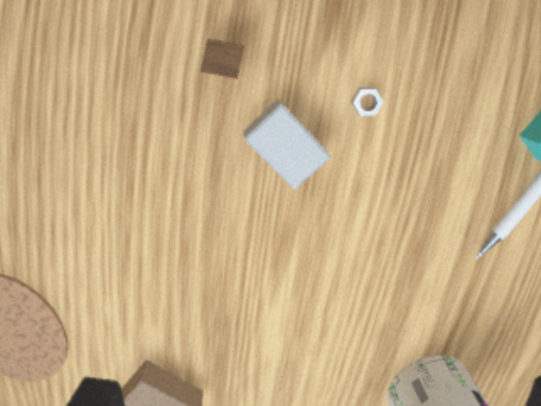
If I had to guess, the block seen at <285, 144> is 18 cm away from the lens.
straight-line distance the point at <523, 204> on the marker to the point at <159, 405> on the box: 31 cm
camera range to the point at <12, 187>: 27 cm
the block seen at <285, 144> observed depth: 25 cm
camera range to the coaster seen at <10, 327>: 30 cm
